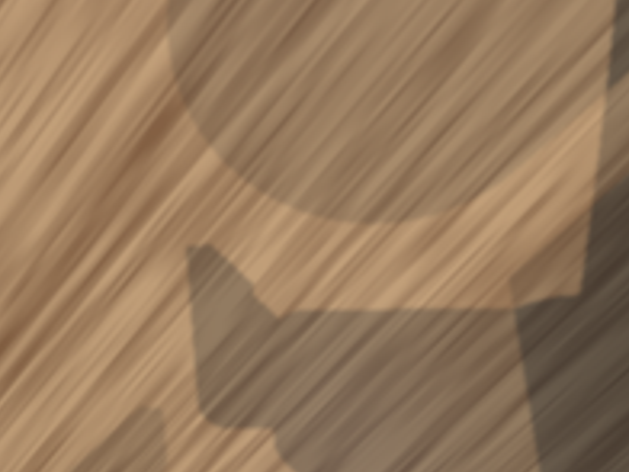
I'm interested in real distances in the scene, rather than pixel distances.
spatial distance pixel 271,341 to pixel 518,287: 5.1 centimetres.
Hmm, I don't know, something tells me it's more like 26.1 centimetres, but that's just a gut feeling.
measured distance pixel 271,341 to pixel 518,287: 5.1 centimetres.
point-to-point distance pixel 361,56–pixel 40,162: 6.4 centimetres.
